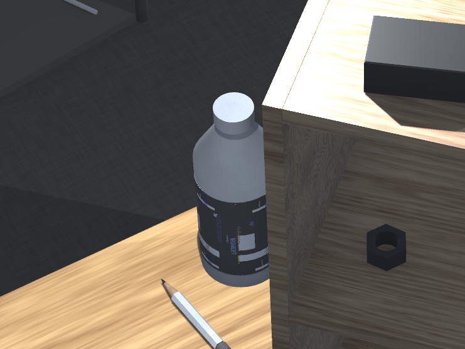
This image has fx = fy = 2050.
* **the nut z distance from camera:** 136 cm
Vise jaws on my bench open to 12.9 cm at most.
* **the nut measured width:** 2.5 cm
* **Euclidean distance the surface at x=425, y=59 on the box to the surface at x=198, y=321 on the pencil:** 45.8 cm
